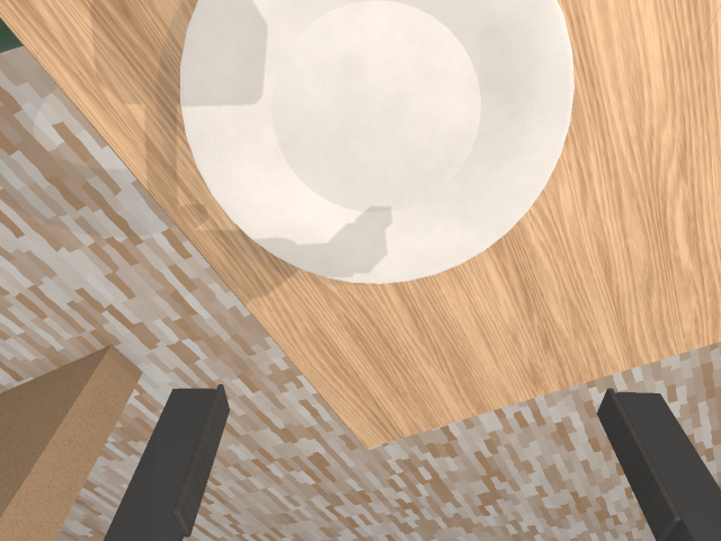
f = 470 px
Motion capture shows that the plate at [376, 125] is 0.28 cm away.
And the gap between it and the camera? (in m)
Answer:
I think there's been a mix-up: it looks like 0.281 m, not 0.28 cm.
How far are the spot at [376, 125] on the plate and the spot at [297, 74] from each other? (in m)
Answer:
0.053 m
